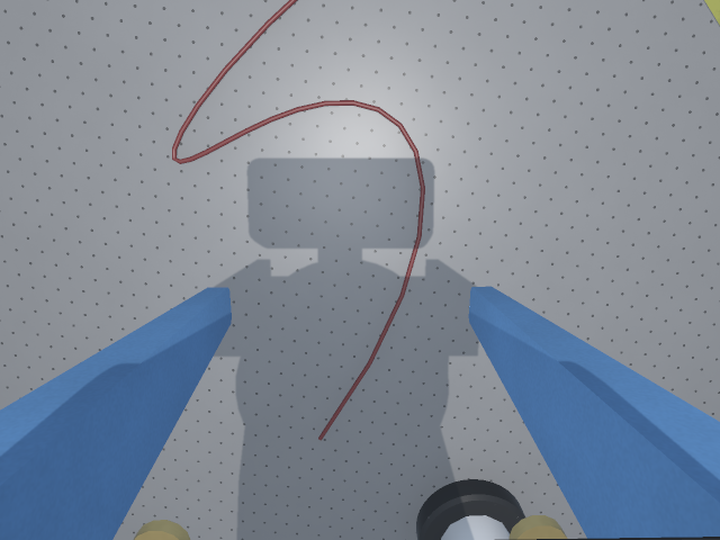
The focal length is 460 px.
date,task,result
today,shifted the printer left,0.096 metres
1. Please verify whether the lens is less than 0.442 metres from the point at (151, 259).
Yes.
